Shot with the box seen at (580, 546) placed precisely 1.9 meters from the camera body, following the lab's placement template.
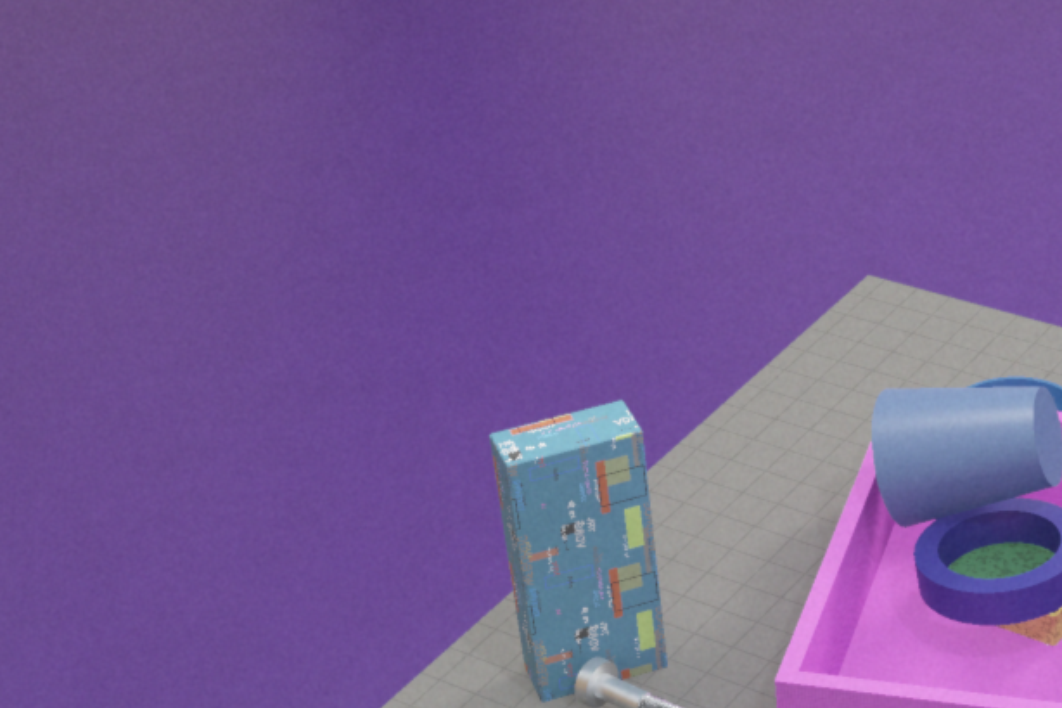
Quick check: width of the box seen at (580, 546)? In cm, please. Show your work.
Distance ≈ 190.0 cm (your figure)
Opposite edges: (508, 562), (652, 540)
Size in pixels = √((652 - 508)² + (562 - 540)²) = 146 px
Focal length ≈ 2500 px
Real size = distance × size in pixels / focal length = 190.0 × 146 / 2500 = 11.1 cm
